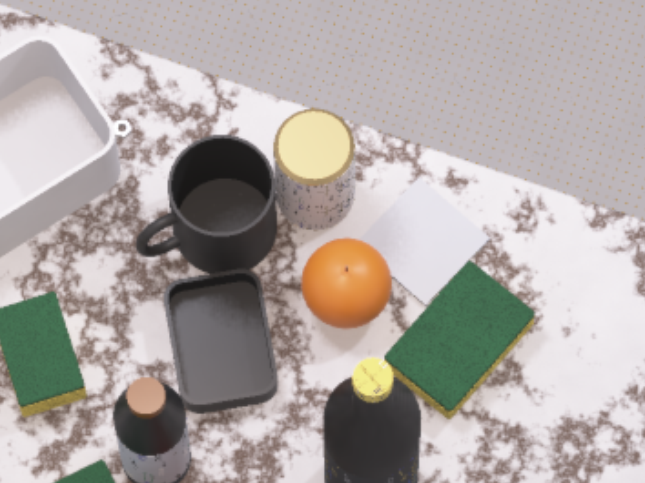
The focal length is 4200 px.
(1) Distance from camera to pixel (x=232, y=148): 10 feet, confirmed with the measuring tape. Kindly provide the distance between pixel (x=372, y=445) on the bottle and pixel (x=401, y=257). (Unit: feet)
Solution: 0.9
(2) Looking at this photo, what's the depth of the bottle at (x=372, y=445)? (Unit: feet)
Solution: 9.4
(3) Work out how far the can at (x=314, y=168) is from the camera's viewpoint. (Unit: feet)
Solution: 9.9
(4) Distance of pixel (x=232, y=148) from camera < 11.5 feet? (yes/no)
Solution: Yes
